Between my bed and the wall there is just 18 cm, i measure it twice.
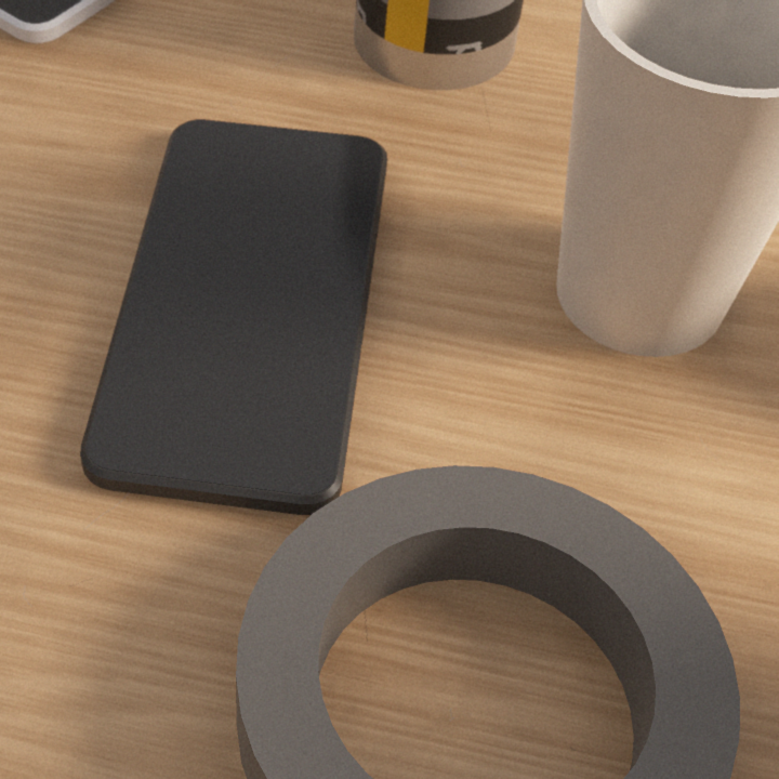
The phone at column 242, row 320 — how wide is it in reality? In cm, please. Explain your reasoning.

Distance from the camera ~ 41.6 cm
Edges: (123, 297), (362, 331)
Size in pixels = sqrt((362 - 123)**2 + (331 - 297)**2) = 241 px
Focal length ~ 1450 px
Actual size = distance from the camera * size in pixels / focal length = 41.6 * 241 / 1450 = 6.9 cm
